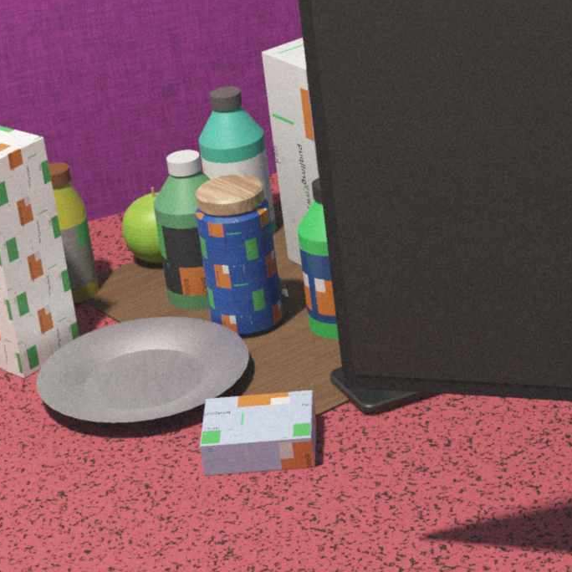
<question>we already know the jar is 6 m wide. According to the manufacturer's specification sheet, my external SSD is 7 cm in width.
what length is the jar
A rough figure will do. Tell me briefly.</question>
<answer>Maybe 14 cm.</answer>
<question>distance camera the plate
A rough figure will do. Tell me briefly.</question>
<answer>It's 175 cm away.</answer>
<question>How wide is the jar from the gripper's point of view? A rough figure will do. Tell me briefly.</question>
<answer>Roughly 6 cm. The 6 m figure must have the wrong number or unit.</answer>
